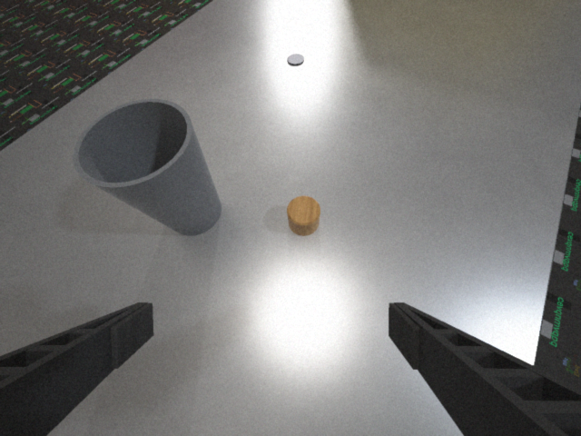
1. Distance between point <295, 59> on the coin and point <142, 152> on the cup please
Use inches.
It comes to 9.5 in.
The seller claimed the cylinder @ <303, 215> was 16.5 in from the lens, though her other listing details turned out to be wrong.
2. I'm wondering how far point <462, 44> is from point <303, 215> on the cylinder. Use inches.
~13.2 in
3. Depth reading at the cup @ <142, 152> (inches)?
7.3 in.
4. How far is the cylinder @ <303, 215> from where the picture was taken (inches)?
The depth is 7.6 in.
